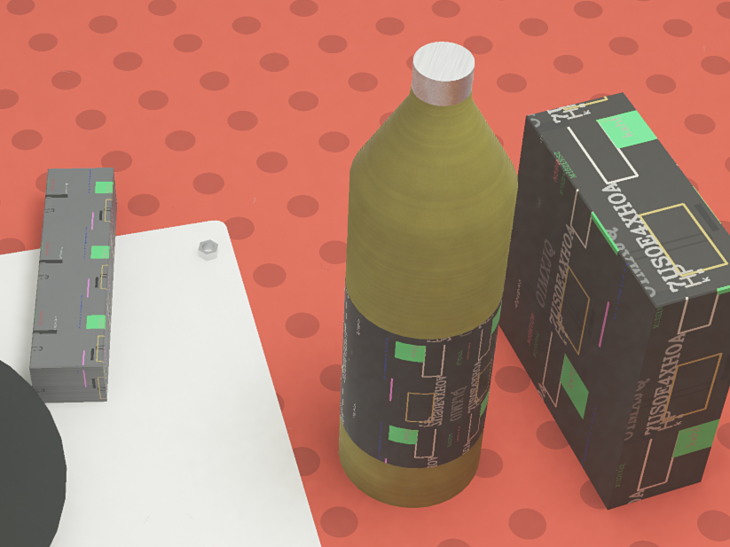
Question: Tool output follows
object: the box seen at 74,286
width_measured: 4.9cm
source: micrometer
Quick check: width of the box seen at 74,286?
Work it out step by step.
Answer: True span = 4.9 cm (given)
So the width is 4.9 cm.
